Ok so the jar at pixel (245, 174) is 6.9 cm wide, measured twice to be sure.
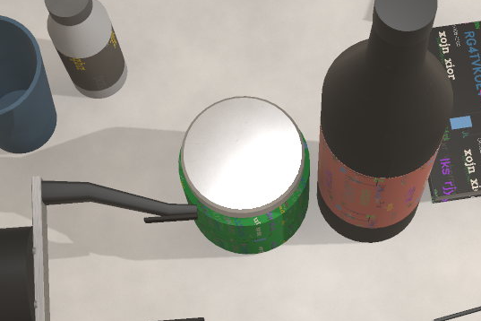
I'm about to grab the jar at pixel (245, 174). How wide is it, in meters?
0.069m wide.
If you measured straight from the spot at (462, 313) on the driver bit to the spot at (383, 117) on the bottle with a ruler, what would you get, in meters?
Straight line: 0.186m.
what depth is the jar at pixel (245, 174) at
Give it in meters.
0.554m from the camera.
